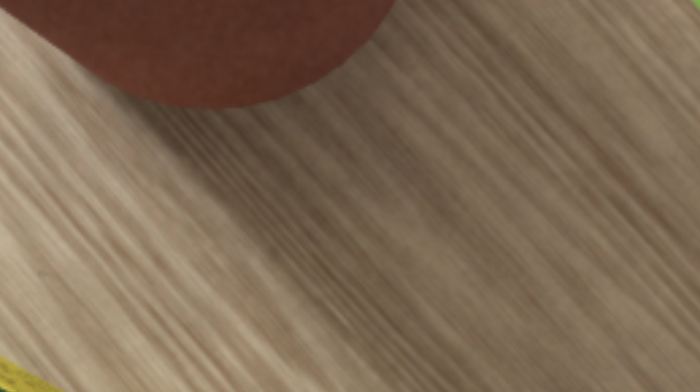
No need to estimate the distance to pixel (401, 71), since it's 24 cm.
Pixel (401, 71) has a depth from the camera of 24 cm.
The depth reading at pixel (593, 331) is 23.3 cm.
